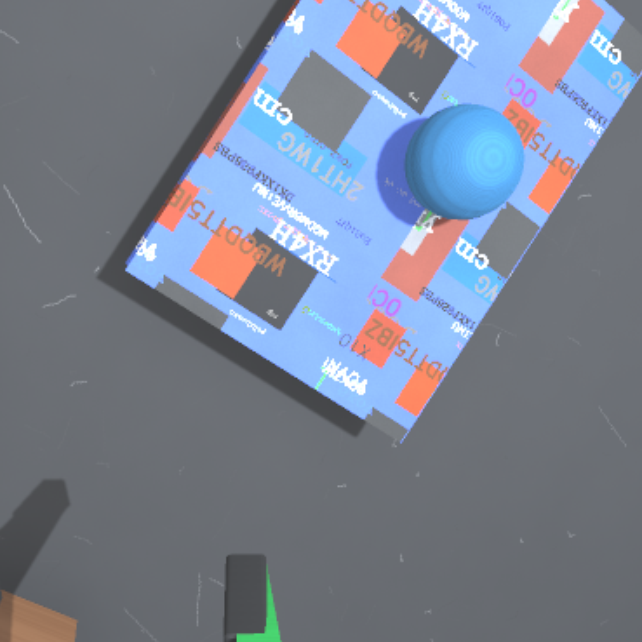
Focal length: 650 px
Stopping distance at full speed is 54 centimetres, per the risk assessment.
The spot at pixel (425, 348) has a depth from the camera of 26.2 centimetres.
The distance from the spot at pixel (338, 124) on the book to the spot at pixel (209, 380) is 11.7 centimetres.
